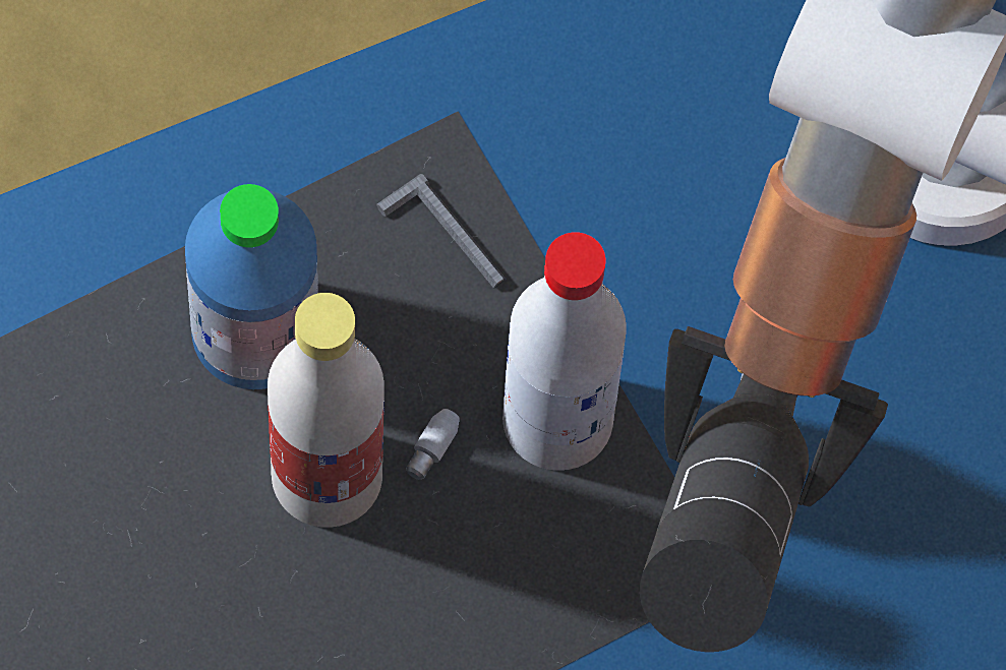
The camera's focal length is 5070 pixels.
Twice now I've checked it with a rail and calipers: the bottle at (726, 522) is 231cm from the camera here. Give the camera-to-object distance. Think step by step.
Distance from the camera ≈ 231.0 cm (given)
No estimate is needed, so the answer is 231.0 cm.
